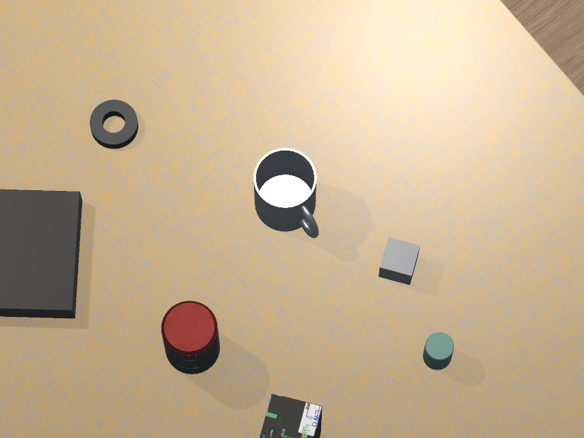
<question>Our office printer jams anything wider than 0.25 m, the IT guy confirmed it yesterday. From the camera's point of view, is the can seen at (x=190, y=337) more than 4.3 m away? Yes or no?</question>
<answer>No.</answer>
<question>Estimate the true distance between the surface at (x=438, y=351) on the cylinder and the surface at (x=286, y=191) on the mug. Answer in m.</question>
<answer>0.32 m.</answer>
